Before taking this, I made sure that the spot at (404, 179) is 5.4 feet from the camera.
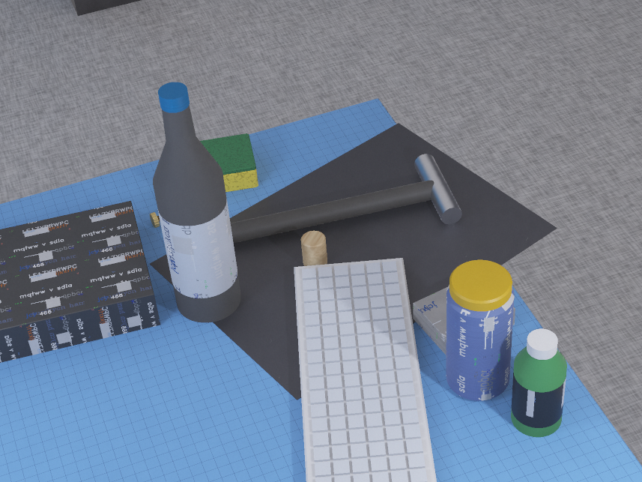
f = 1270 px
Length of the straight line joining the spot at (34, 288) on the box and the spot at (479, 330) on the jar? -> 1.7 feet
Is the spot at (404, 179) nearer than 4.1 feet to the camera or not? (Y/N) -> N
